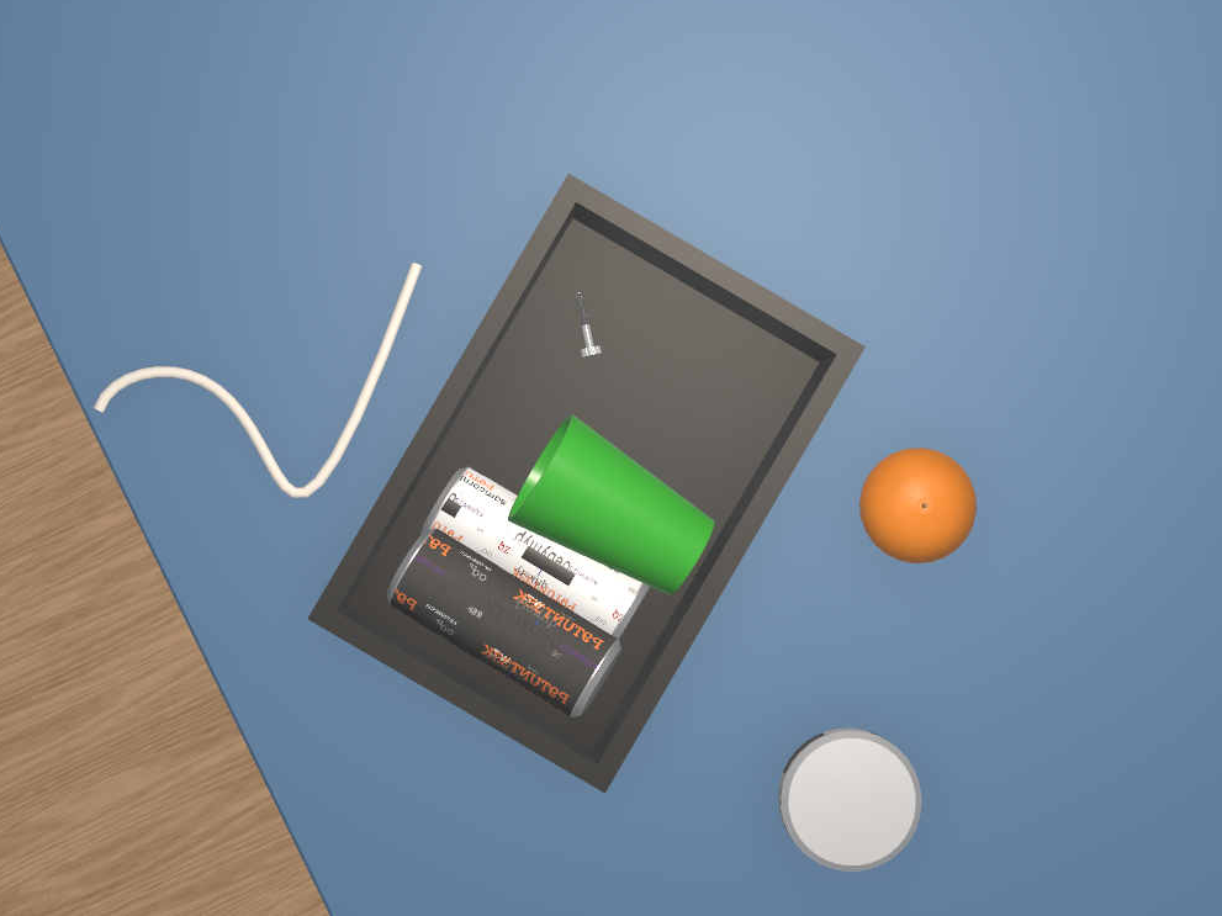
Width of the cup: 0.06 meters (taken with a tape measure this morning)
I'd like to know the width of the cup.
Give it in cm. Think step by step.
Actual size ≈ 6.0 cm (as stated)
Answer: 6.0 cm
